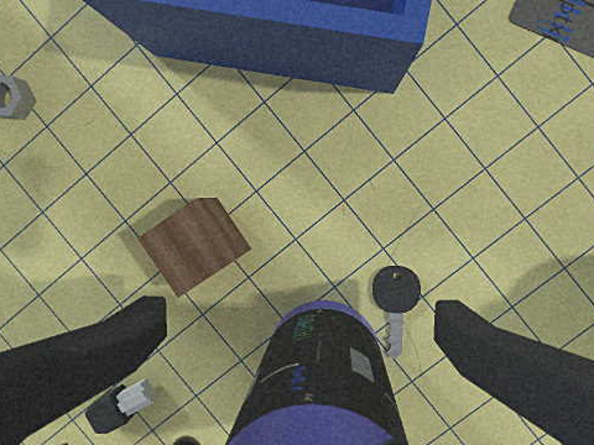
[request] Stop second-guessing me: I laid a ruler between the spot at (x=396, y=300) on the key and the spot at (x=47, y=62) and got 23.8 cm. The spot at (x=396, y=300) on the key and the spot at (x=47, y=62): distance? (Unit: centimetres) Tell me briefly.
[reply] I get 23.8 cm.
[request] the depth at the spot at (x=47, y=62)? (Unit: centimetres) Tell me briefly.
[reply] 23.2 cm from the camera.
